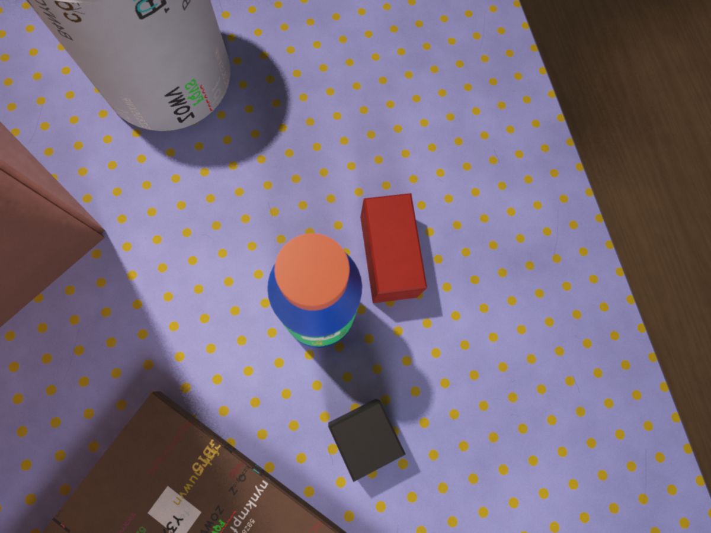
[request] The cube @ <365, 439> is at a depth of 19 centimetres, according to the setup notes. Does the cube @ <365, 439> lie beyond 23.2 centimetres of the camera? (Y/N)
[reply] N
